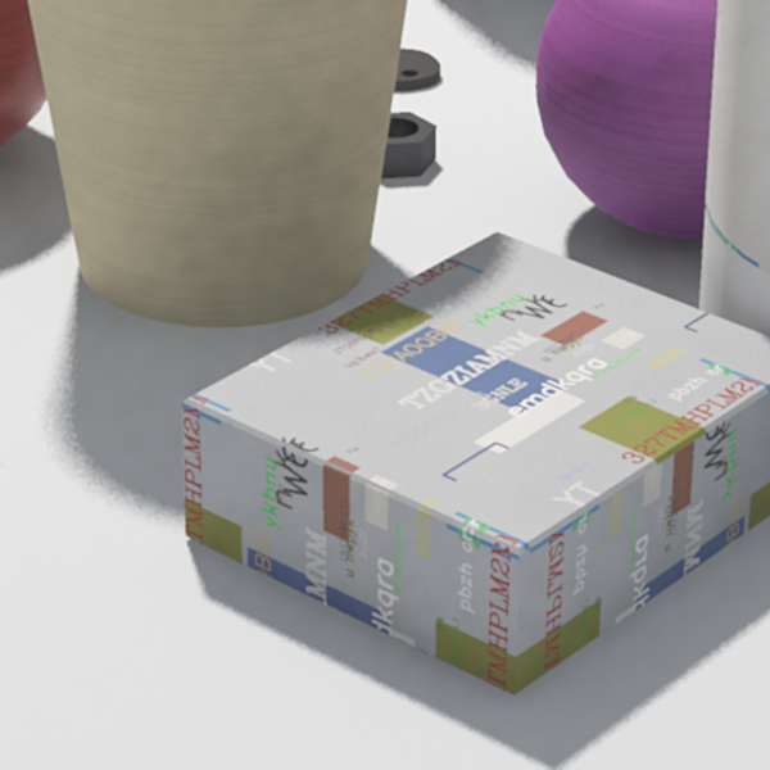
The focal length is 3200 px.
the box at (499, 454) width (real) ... 3.6 inches
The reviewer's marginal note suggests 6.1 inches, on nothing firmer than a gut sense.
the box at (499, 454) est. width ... 3.6 inches
